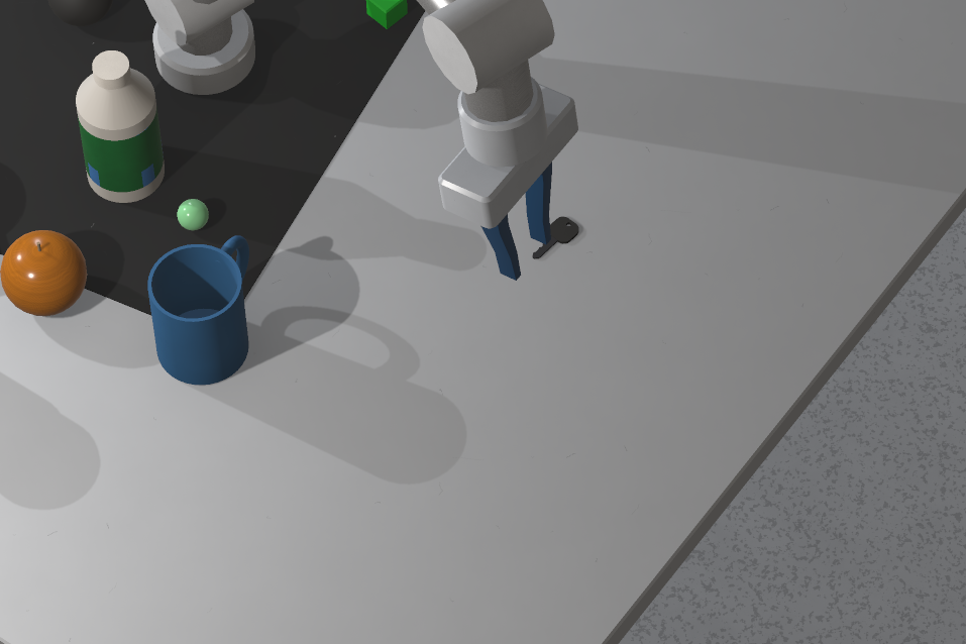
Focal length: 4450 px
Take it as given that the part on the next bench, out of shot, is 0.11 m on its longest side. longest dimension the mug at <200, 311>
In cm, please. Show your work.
Depth ≈ 354.9 cm
Endpoints: (198, 244), (198, 384)
Span in the image = 384 − 244 = 140 px
Physical span = depth × span in the image ÷ focal length = 354.9 × 140 ÷ 4450 = 11.2 cm
